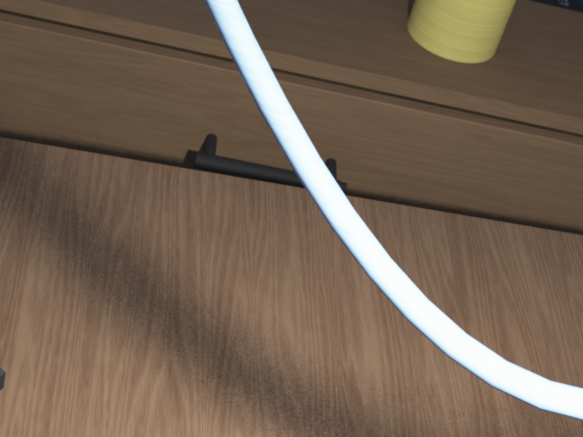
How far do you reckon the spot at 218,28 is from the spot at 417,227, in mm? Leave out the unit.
415
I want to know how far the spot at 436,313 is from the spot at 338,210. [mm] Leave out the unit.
44
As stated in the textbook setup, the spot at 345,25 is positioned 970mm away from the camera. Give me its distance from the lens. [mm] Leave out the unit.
970
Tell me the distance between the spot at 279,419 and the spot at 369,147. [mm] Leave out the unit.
337
